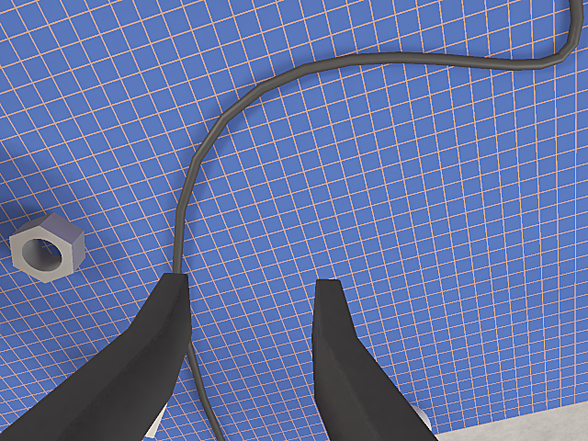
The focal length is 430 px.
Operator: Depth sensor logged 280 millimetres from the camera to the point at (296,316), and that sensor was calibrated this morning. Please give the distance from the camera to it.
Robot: 280 millimetres.
